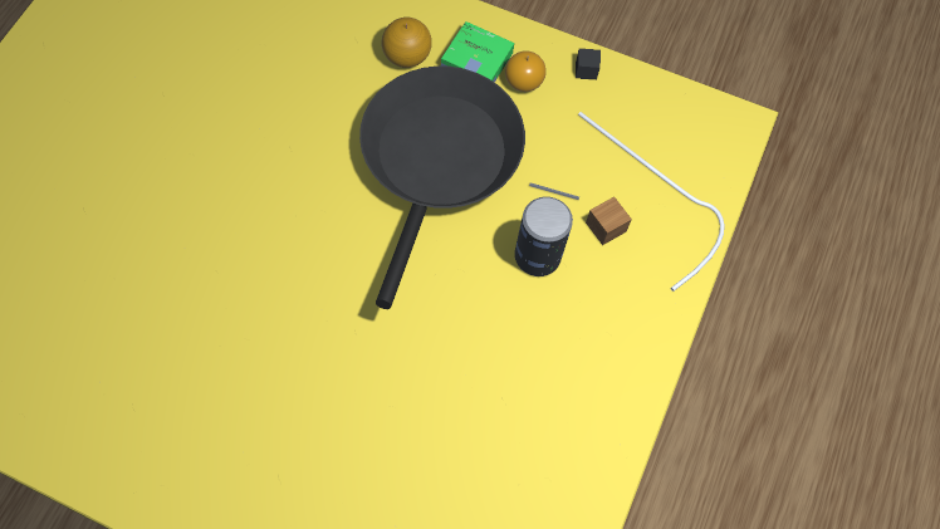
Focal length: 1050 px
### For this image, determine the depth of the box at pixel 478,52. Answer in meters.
~1.6 metres

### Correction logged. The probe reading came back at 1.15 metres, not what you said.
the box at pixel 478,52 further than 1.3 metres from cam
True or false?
False

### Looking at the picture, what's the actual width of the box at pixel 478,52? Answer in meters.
~0.06 metres

